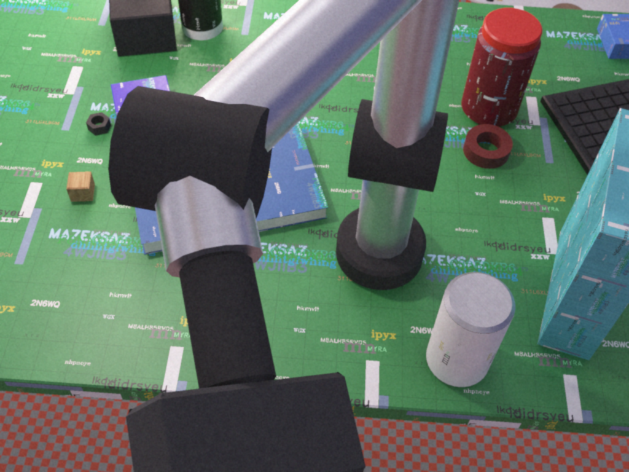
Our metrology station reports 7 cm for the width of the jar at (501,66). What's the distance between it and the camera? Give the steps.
Real size = 7.0 cm, as given
Edges: (472, 57), (529, 76)
Size in the image = sqrt((529 - 472)^2 + (76 - 57)^2) = 60 px
Focal length: about 780 px
Depth = focal length * real size / size in the image = 780 * 7.0 / 60 = 91.0 cm
